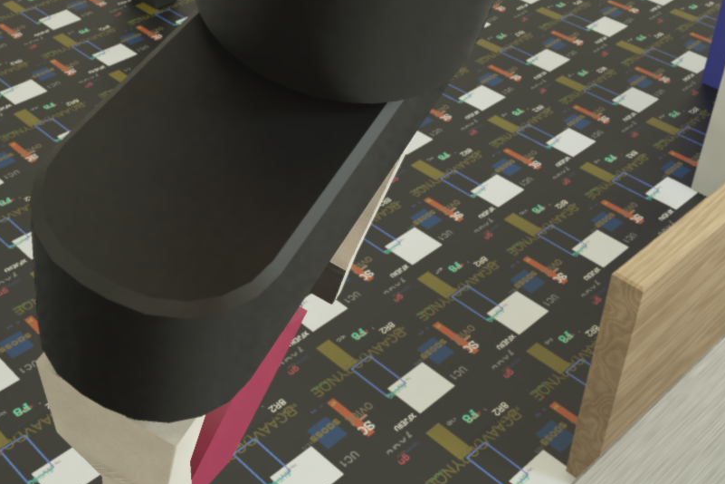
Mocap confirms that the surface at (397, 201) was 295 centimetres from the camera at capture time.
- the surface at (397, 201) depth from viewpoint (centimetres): 295
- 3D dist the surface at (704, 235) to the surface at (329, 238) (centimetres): 179
